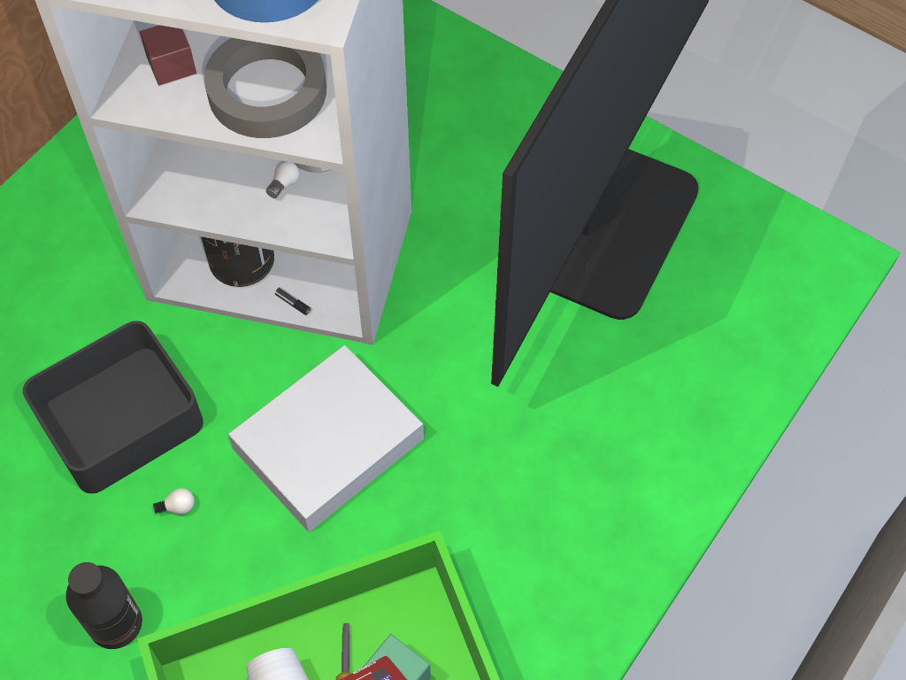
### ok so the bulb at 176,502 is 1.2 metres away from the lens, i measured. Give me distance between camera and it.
1.2 metres.

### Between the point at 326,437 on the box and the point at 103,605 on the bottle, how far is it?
0.24 metres.

